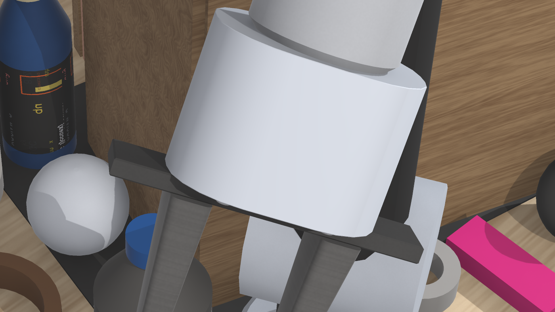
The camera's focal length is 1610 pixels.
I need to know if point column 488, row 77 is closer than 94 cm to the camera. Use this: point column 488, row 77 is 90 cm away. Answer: yes
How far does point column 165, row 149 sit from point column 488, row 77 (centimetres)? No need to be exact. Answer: 19
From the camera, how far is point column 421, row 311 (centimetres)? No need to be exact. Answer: 93
